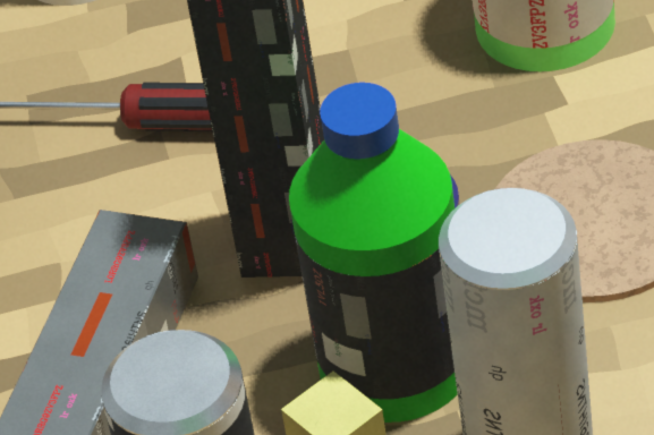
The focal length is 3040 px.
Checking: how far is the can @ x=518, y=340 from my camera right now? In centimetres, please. Around 117 centimetres.
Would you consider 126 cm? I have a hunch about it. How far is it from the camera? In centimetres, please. Around 117 centimetres.
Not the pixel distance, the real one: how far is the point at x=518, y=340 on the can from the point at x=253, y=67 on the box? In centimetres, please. Around 17.2 centimetres.
